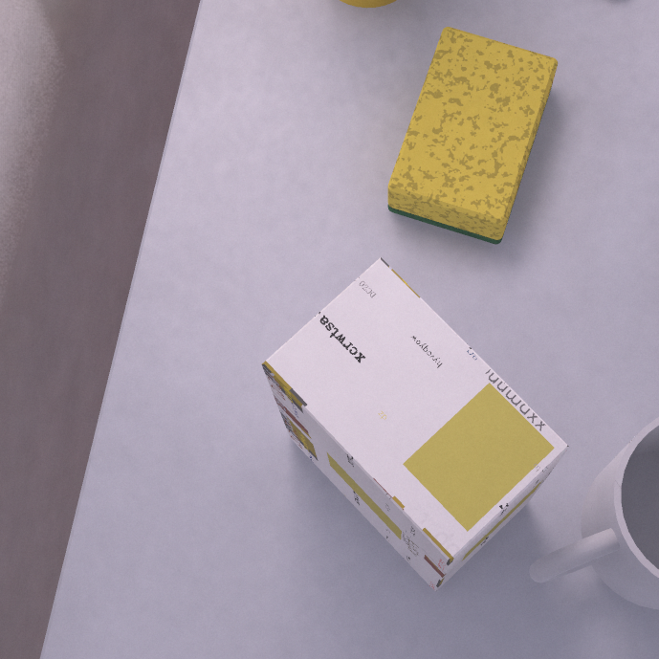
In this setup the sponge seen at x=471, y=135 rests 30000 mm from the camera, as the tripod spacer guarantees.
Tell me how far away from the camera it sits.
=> About 666 mm, going by the photo. Is 30000 mm a typo?
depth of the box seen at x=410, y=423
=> 503 mm
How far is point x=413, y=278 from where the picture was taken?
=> 681 mm
